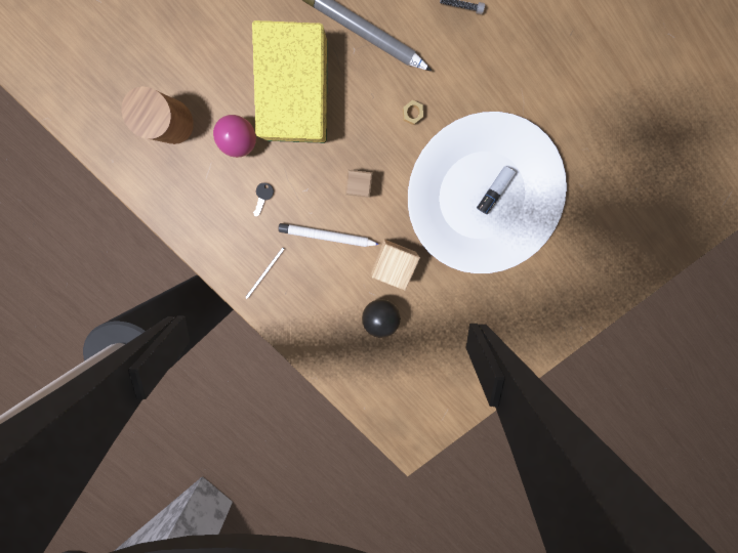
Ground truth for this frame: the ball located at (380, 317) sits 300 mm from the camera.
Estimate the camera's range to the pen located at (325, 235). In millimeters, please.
308 mm
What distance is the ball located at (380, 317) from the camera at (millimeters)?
300 mm
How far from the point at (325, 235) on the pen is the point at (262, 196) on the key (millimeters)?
60 mm
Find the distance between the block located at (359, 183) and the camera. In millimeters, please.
287 mm
